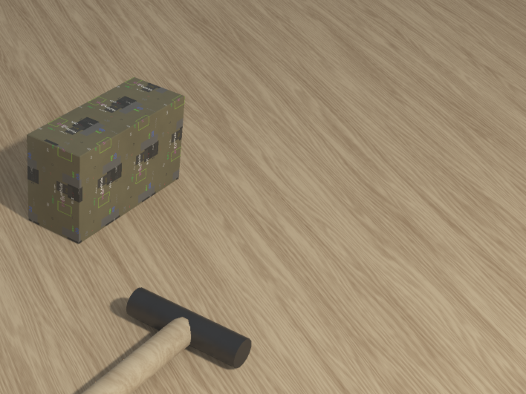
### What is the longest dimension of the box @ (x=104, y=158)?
179 mm

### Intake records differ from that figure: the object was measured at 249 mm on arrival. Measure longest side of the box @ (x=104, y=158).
249 mm

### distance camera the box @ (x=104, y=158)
1442 mm

